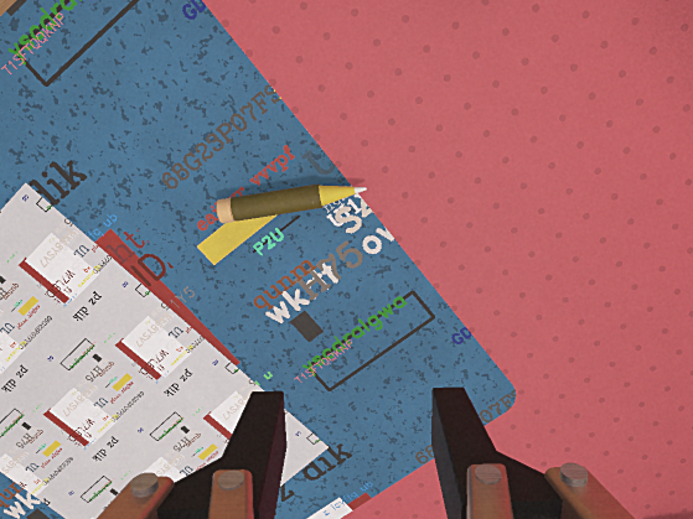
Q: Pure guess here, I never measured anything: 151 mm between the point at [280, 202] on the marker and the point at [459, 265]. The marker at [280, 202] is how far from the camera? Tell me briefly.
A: Close to 384 mm.
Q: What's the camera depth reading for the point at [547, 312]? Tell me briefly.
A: 426 mm.
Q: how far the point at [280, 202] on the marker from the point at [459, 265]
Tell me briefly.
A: Around 135 mm.
